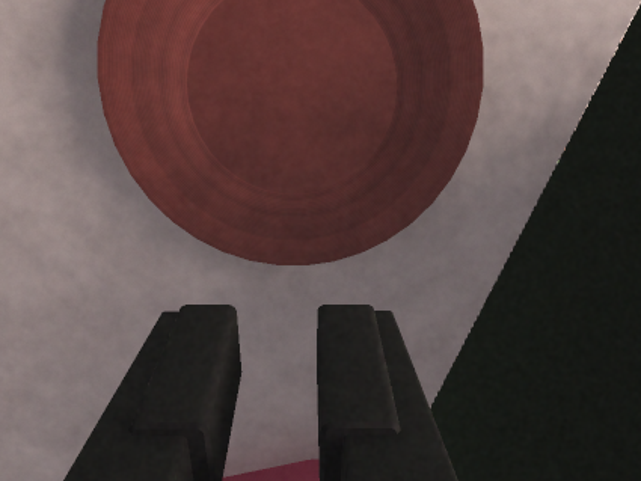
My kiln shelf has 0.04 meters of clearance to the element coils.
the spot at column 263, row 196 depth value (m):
0.369
